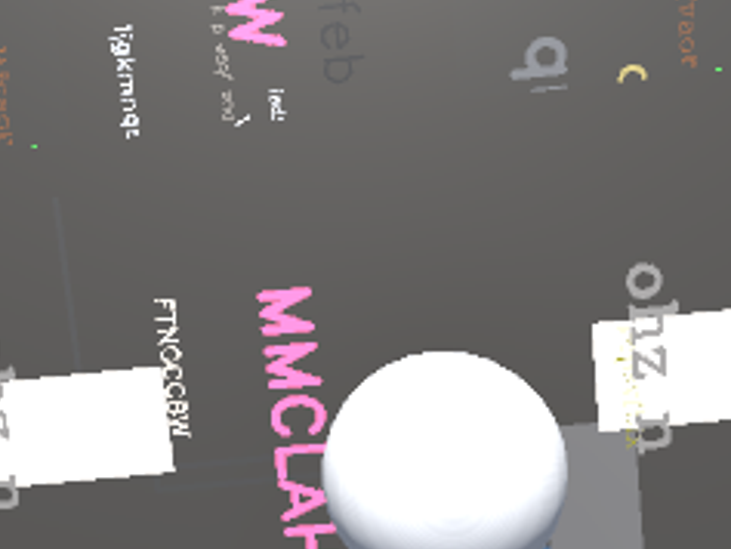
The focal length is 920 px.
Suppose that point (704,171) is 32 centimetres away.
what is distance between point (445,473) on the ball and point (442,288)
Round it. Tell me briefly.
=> 9 centimetres
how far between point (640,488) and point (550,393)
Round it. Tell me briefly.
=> I get 5 centimetres.
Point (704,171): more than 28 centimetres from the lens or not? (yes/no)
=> Yes
